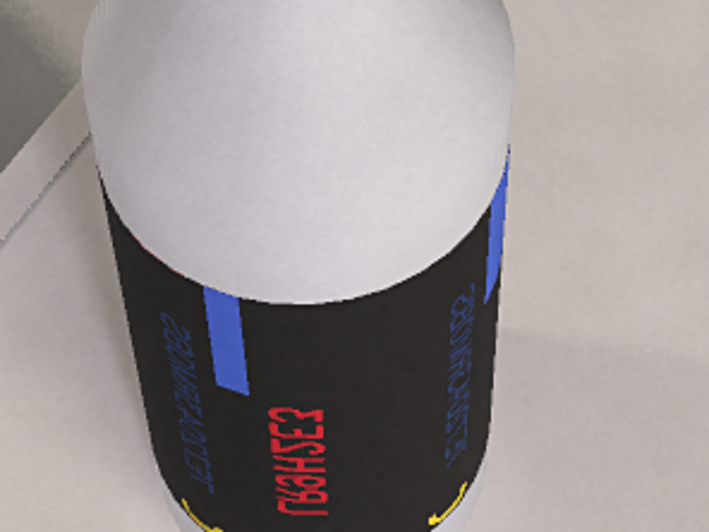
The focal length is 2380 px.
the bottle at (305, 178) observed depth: 13.7 inches
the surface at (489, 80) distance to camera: 14.2 inches
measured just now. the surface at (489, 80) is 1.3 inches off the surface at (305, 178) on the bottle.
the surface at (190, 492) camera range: 17.1 inches
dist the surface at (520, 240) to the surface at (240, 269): 6 inches
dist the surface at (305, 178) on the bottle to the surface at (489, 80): 1.3 inches
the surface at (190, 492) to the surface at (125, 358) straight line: 2.1 inches
